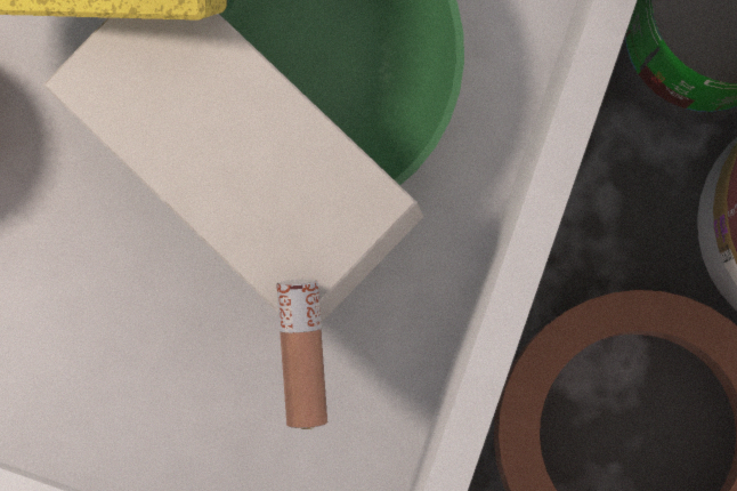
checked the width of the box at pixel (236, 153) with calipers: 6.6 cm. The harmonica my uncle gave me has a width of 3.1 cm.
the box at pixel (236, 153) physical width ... 6.6 cm
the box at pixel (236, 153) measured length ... 13.9 cm
